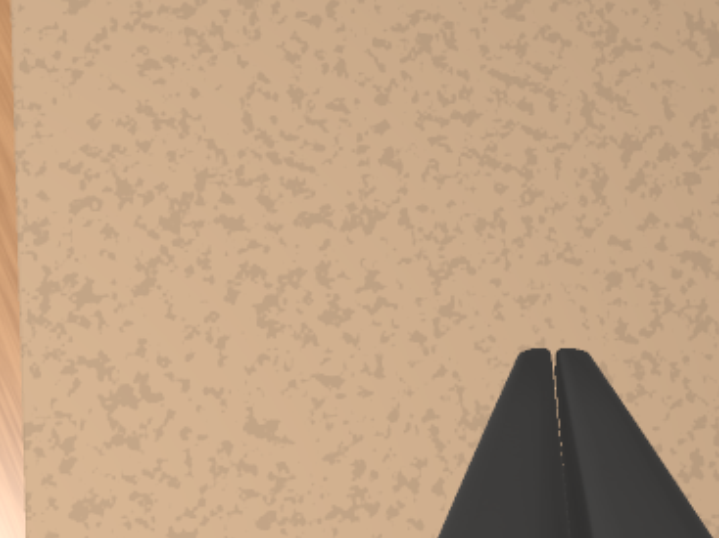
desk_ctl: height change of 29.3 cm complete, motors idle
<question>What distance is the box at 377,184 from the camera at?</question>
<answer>20.6 cm.</answer>
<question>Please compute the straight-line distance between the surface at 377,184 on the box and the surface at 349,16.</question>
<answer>4 cm.</answer>
